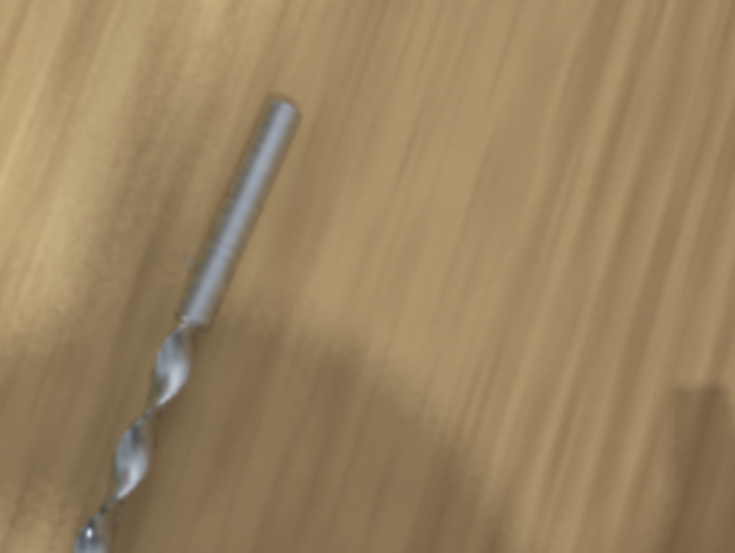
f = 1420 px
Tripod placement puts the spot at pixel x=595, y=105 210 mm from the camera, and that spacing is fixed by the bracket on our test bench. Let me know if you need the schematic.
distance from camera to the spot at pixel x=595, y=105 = 210 mm
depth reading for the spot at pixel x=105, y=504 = 190 mm
